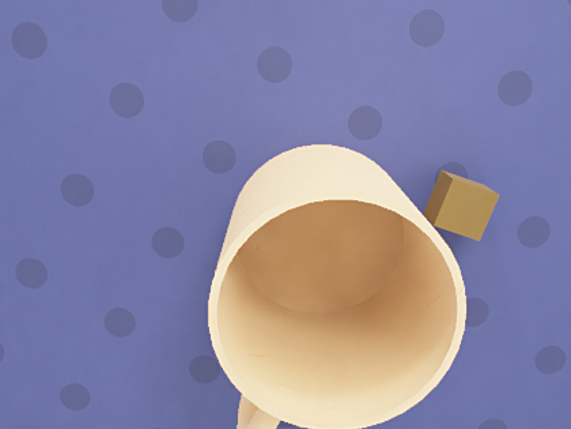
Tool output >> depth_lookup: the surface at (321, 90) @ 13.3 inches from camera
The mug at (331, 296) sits 14.2 inches from the camera.
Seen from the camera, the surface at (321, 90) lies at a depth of 13.3 inches.
